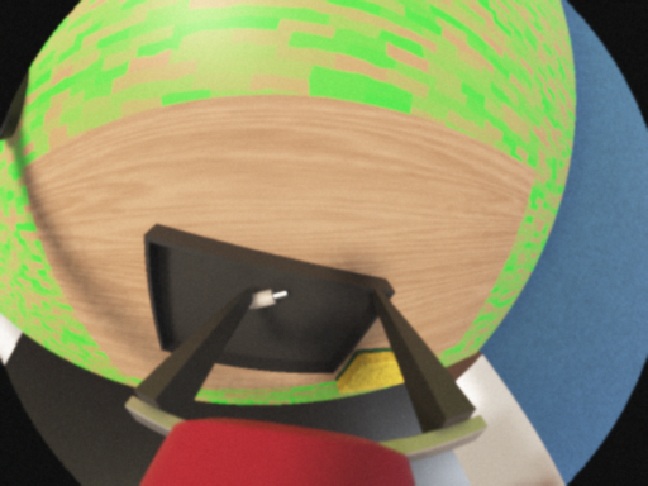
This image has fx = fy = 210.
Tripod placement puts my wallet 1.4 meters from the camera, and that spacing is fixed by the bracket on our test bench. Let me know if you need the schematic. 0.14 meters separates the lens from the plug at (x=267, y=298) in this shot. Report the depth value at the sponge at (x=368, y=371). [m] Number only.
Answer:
0.206
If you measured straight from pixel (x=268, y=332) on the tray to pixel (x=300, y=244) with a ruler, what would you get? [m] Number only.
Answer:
0.088
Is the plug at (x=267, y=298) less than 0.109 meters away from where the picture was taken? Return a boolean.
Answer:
False
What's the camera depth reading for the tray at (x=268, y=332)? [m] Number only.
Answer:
0.17
